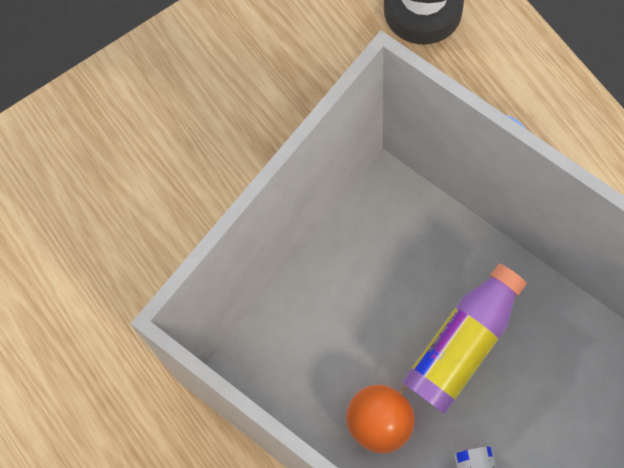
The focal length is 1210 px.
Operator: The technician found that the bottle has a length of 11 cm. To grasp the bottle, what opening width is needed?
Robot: 4 cm
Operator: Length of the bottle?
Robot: 11 cm
